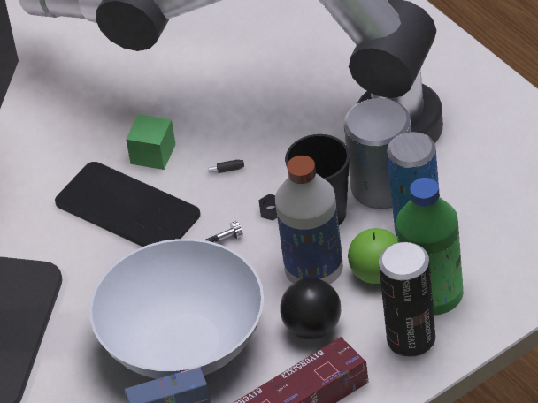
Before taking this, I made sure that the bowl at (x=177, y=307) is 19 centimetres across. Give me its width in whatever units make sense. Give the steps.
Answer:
Physical size ≈ 19.0 cm (as stated)
There's nothing to calculate: the width is 19.0 cm.
